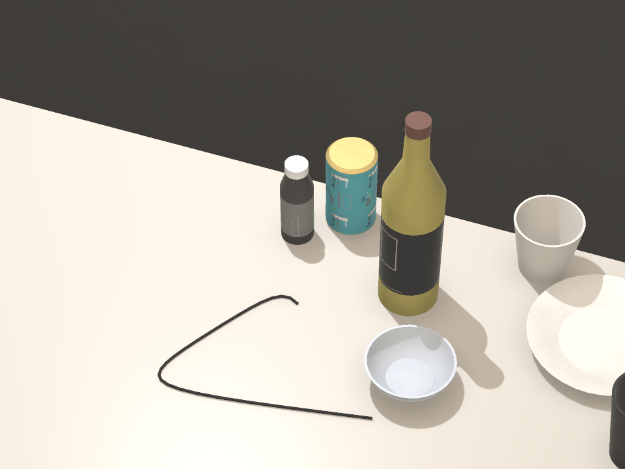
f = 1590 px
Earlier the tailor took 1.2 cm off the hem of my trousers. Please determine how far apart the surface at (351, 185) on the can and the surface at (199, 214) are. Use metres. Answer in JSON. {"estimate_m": 0.22}
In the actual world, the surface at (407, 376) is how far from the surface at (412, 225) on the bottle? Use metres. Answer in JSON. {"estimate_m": 0.19}
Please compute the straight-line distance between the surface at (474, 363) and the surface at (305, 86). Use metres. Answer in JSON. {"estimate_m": 0.75}
